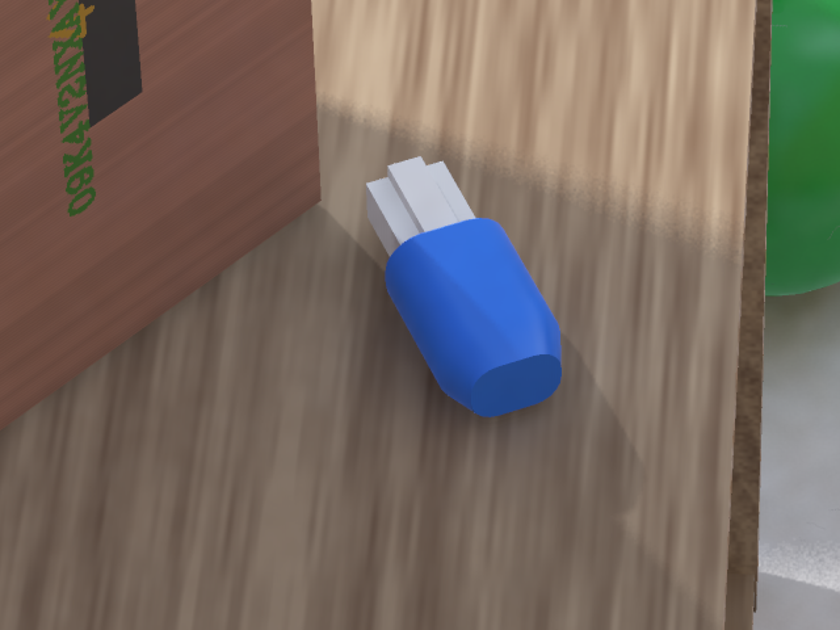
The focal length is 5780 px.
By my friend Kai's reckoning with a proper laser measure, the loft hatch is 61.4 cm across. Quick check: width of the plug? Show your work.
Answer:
Distance from the camera ~ 79.4 cm
Opposite edges: (402, 318), (518, 254)
Apparent size = sqrt((518 - 402)**2 + (318 - 254)**2) = 132 px
Physical size = distance from the camera * apparent size / focal length = 79.4 * 132 / 5780 = 1.8 cm
